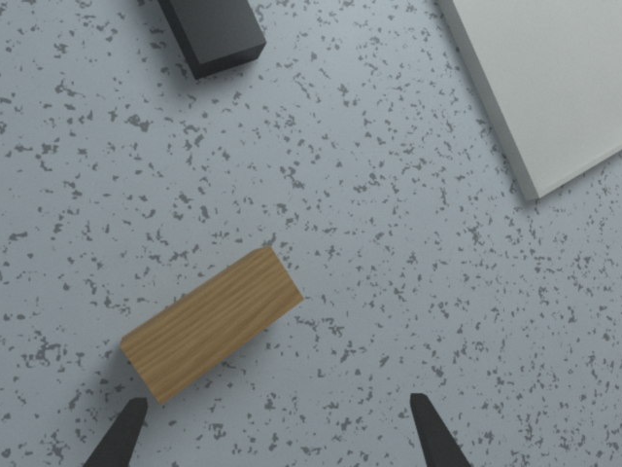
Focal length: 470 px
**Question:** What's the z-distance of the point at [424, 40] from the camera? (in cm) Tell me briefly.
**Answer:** The distance between the lens and the point at [424, 40] is 32.3 cm.

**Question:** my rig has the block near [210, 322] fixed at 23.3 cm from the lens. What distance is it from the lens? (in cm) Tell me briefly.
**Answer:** Measured from the camera, the block near [210, 322] is 23.3 cm away.

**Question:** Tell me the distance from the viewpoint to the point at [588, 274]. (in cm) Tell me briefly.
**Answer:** The range from the camera to the point at [588, 274] is 37.3 cm.

